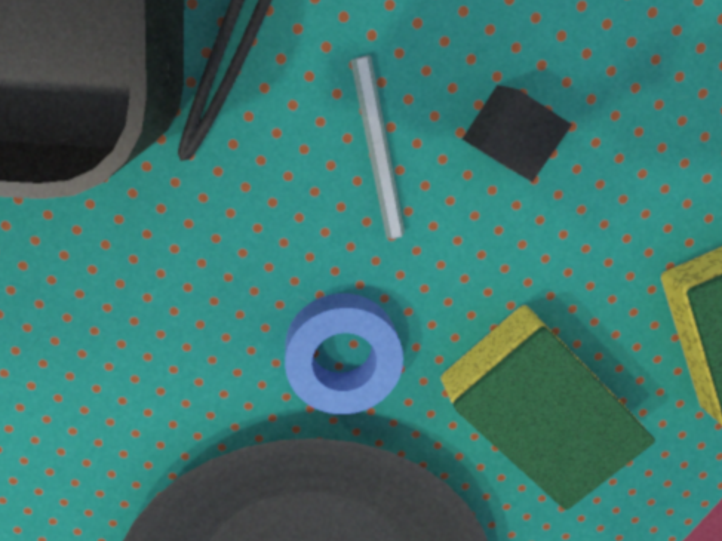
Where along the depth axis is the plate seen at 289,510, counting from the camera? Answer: Approx. 35.8 centimetres
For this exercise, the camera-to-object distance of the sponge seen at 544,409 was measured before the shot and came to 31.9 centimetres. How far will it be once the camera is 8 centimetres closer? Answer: 23.9 centimetres
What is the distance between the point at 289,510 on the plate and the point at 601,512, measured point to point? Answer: Approx. 18.2 centimetres
